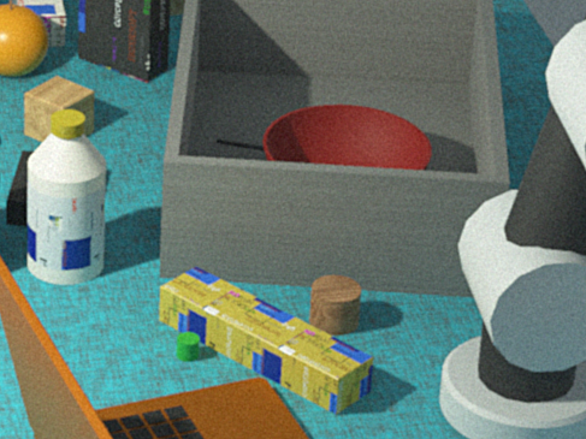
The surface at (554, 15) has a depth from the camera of 4.53 m.
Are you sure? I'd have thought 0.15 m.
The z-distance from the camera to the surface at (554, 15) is 4.53 m.
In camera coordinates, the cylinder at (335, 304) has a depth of 2.29 m.
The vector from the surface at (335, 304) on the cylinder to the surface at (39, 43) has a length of 0.52 m.
